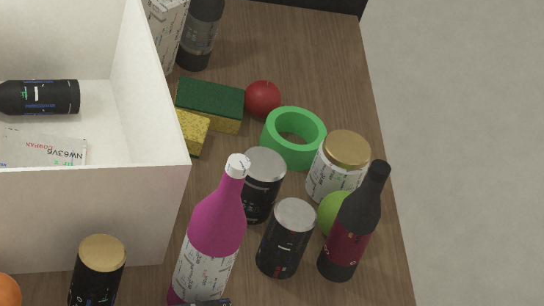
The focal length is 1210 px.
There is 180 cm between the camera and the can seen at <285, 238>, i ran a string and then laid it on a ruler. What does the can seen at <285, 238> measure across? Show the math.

Distance from the camera = 180.0 cm (your figure)
Edge pixels: (265, 229), (305, 247)
Apparent size = sqrt((305 - 265)^2 + (247 - 229)^2) = 44 px
Real size = distance from the camera * apparent size / focal length = 180.0 * 44 / 1210 = 6.5 cm
